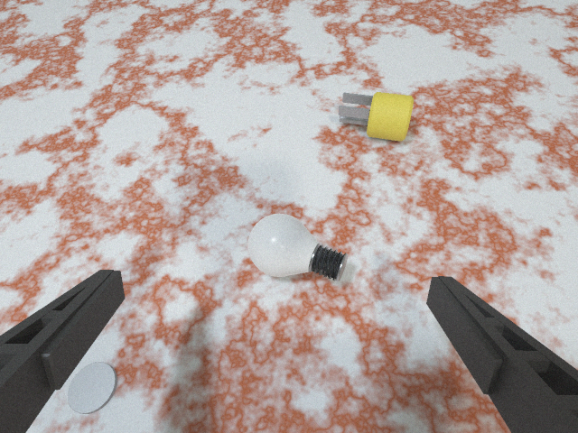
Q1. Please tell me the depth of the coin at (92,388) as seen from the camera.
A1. 148 millimetres

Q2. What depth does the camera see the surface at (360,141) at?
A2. 223 millimetres

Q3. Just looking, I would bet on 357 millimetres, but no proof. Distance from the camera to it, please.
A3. 223 millimetres

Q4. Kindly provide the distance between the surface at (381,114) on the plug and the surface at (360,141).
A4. 24 millimetres

